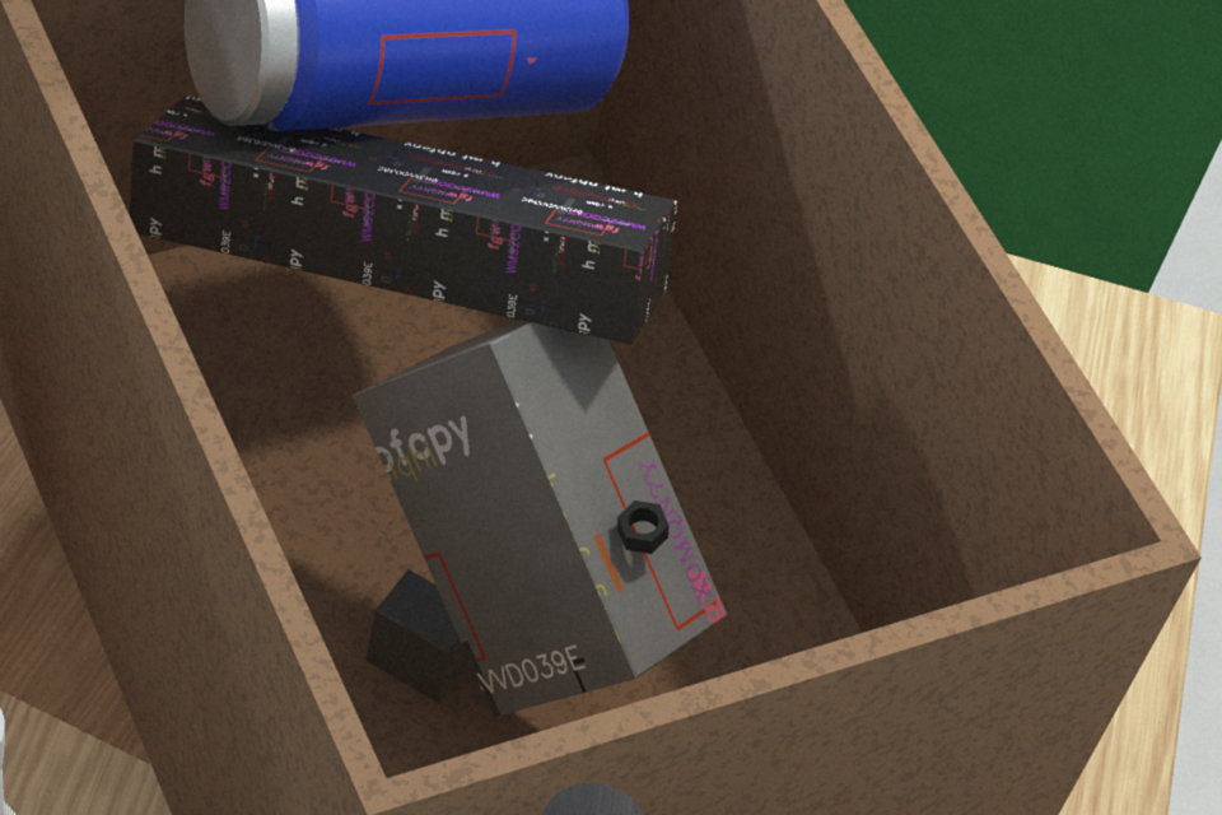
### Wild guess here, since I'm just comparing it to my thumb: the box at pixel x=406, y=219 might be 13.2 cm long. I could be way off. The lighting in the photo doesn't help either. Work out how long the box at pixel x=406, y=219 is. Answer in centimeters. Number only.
19.7

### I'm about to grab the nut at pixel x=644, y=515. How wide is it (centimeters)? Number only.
1.8

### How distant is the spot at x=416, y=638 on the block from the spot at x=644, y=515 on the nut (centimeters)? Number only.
12.4

